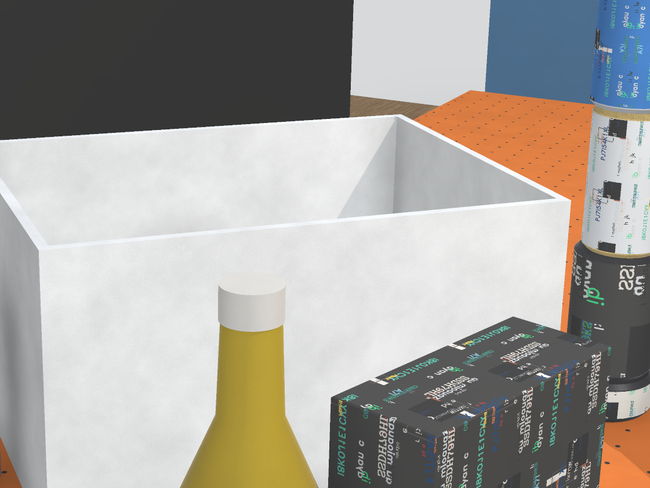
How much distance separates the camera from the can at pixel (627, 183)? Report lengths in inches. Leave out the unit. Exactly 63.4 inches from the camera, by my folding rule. 63.4
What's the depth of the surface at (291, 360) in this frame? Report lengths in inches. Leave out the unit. 55.8
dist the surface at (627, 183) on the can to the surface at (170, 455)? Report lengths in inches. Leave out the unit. 23.8
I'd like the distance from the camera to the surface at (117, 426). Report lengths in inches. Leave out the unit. 53.8
